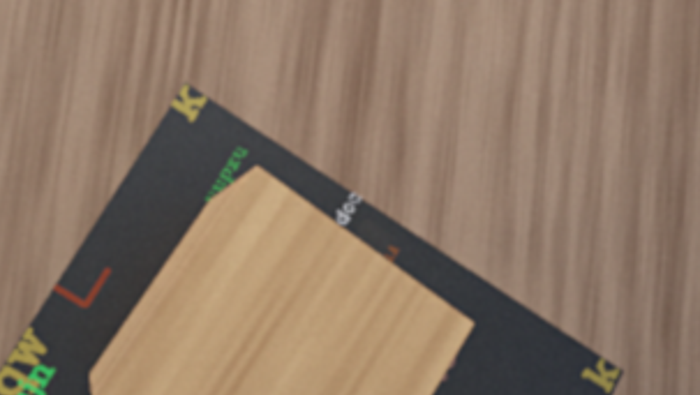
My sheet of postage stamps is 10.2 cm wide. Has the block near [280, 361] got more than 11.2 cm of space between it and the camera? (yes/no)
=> yes
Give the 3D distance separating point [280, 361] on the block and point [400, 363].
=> around 2.8 cm
